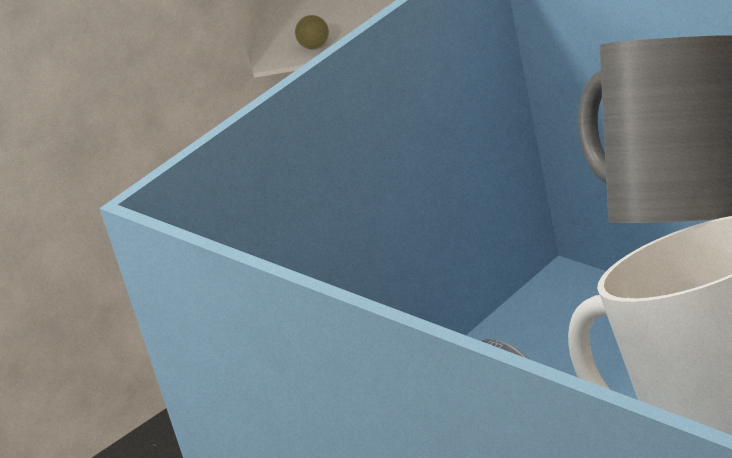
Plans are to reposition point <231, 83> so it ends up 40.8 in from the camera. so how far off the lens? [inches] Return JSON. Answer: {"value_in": 61.9}
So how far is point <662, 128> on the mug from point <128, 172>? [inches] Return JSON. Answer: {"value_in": 27.7}
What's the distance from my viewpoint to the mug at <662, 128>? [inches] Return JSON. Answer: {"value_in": 35.7}
